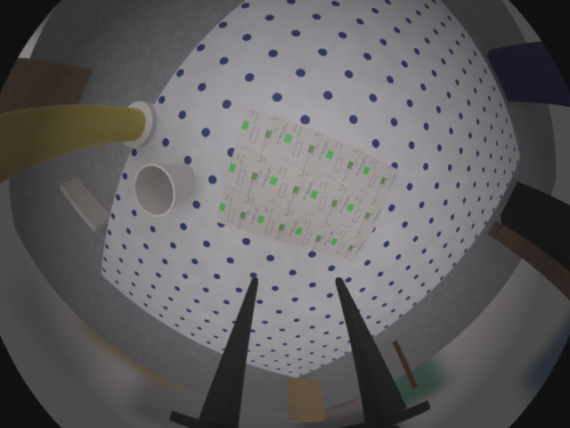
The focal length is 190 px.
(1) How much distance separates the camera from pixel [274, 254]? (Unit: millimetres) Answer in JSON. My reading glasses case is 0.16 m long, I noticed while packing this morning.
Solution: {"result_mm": 374}
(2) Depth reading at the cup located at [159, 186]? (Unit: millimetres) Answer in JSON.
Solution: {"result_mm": 280}
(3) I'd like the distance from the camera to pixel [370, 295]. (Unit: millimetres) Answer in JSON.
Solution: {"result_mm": 431}
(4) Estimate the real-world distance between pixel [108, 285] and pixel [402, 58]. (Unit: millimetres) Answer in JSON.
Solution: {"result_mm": 2658}
